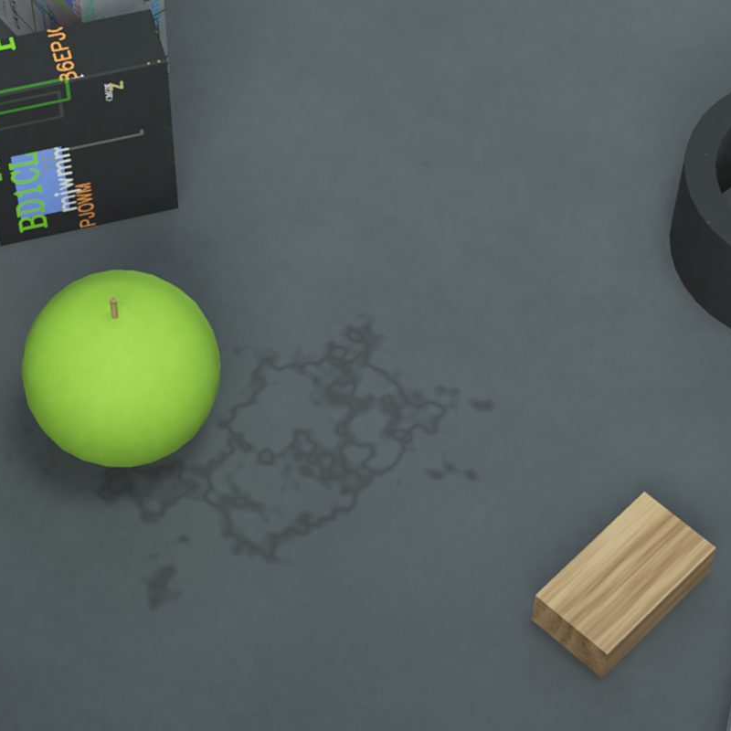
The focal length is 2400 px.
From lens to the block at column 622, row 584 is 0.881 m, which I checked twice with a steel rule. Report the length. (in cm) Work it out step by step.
Distance from the camera = 88.1 cm (as stated)
Endpoints: (561, 644), (684, 522)
Apparent size = √((684 - 561)² + (644 - 522)²) = 173 px
Physical size = distance from the camera · apparent size / focal length = 88.1 · 173 / 2400 = 6.4 cm
